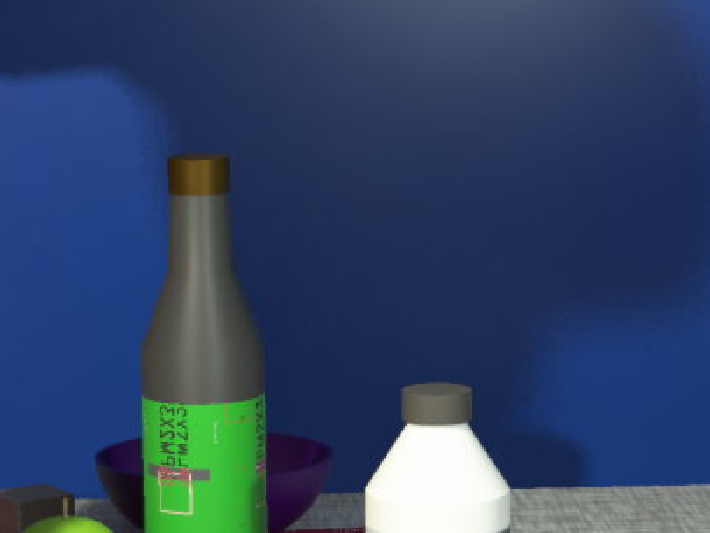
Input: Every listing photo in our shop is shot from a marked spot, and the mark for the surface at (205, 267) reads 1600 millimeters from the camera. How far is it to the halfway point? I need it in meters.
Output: Going by the figure you gave, it's 0.8 meters.
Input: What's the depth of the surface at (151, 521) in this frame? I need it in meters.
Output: The camera depth at the surface at (151, 521) is 1.62 meters.
